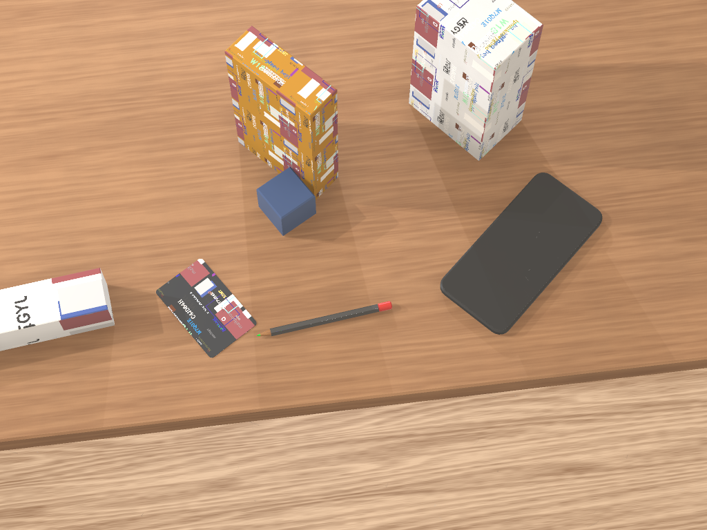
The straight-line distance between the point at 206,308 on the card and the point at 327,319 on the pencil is 11.3 cm.
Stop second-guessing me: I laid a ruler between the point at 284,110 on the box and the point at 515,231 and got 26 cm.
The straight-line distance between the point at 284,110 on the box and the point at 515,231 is 26 cm.
